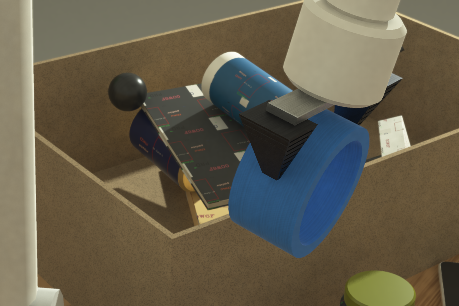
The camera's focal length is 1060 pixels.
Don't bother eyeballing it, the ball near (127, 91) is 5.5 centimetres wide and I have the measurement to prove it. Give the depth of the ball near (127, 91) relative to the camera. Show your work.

Actual size ≈ 5.5 cm (from the question)
Opposite edges: (108, 92), (146, 92)
Size in the image = 146 - 108 = 38 px
Distance = focal length * actual size / size in the image = 1060 * 5.5 / 38 = 153.4 cm
